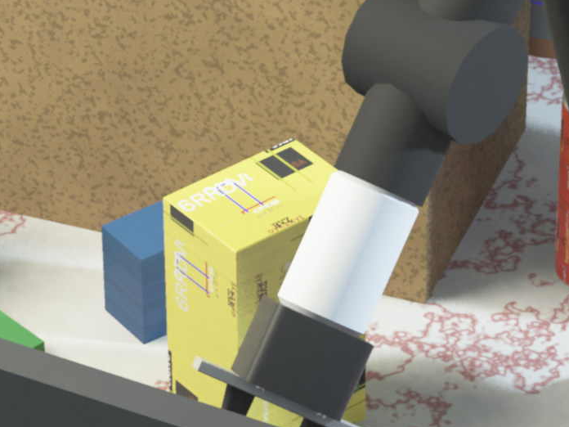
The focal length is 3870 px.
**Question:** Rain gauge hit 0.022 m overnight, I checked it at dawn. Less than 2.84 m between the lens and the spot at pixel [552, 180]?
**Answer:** yes

